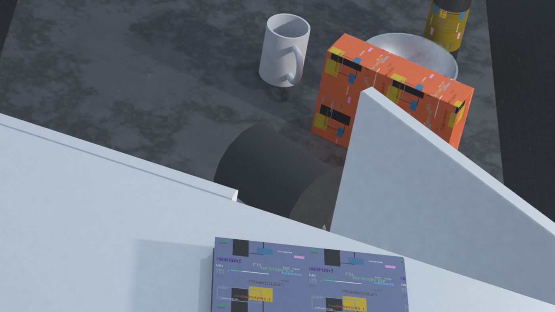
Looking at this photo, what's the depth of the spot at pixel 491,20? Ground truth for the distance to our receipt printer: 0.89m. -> I'd say 3.96m.
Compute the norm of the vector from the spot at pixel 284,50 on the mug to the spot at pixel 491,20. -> I'd say 1.57m.
